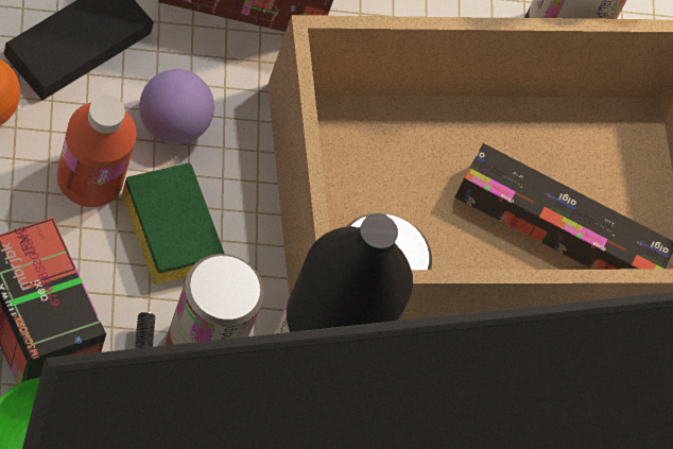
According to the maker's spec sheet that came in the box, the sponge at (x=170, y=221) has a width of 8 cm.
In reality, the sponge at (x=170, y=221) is 8 cm wide.
